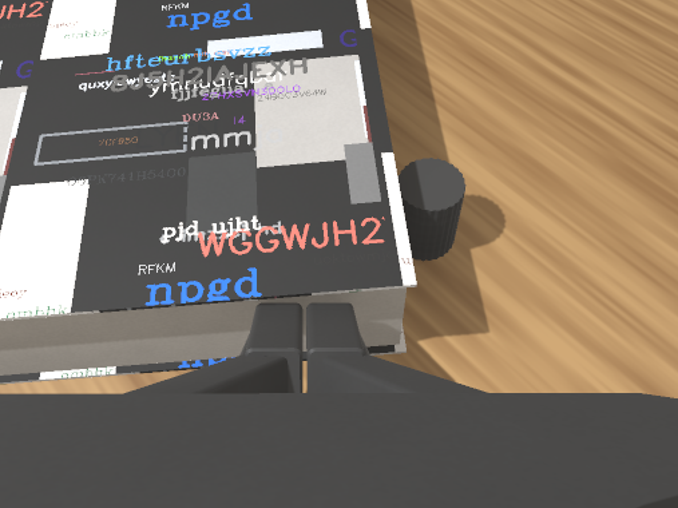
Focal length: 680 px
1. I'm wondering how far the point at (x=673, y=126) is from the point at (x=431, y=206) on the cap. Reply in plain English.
Somewhere around 9.2 centimetres.
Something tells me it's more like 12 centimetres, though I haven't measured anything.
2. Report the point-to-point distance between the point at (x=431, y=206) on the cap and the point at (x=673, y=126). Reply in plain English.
About 9.2 centimetres apart.
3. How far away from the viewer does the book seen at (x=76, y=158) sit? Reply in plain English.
The depth is 16.5 centimetres.
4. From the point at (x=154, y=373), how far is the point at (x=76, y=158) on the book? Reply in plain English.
~5.7 centimetres
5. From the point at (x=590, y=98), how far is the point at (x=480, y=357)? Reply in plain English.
approx 9.7 centimetres
